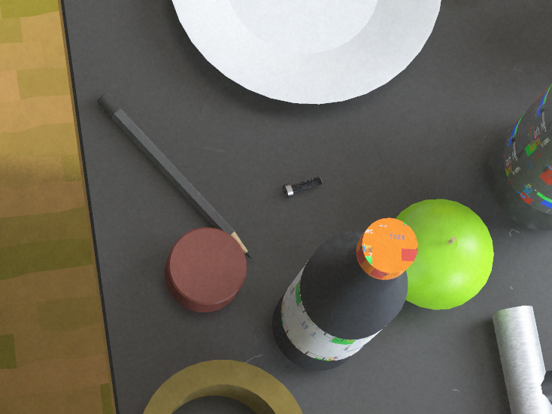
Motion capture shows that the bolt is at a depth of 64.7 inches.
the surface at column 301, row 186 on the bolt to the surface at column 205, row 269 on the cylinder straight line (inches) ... 5.1
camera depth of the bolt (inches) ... 64.7
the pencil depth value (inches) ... 64.3
